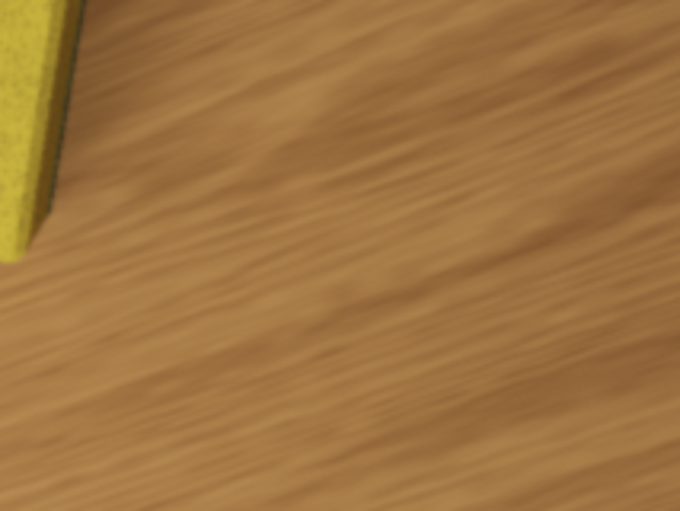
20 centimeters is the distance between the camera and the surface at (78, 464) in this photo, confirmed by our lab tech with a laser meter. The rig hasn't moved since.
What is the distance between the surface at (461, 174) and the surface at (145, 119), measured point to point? 5.7 centimeters
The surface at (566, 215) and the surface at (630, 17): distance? 3.6 centimeters
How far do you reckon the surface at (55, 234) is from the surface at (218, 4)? 5 centimeters
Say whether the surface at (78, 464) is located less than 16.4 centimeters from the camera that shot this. No
